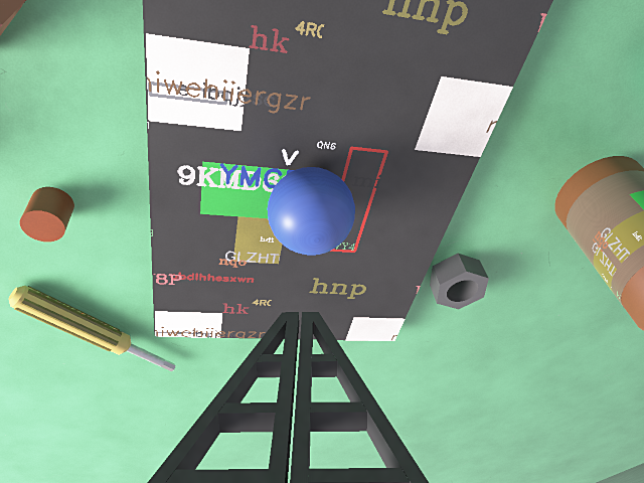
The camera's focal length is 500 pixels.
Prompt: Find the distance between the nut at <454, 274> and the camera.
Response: Roughly 319 mm.

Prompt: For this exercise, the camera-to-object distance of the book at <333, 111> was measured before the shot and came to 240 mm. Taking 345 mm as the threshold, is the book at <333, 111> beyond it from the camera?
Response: No.

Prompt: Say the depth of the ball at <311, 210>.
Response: Roughly 230 mm.

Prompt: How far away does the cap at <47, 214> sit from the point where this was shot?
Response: Roughly 249 mm.

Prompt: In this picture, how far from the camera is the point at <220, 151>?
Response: Roughly 247 mm.

